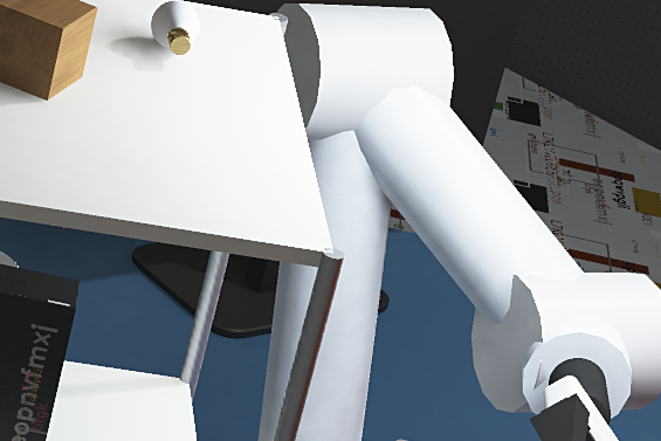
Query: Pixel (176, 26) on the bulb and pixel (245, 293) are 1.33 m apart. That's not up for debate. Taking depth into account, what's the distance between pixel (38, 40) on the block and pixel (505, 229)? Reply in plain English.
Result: The direct distance between pixel (38, 40) on the block and pixel (505, 229) works out to 0.74 m.
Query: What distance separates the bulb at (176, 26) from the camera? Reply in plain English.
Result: The bulb at (176, 26) sits 2.58 m from the camera.
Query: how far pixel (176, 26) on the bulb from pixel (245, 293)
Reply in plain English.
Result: Between pixel (176, 26) on the bulb and pixel (245, 293), the distance is 1.33 m.
